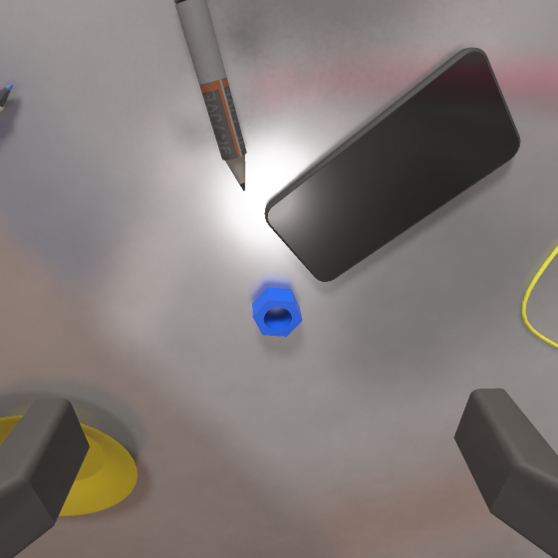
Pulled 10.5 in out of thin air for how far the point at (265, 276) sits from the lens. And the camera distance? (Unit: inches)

About 10.9 in.

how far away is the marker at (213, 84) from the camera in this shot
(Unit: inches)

About 7.7 in.

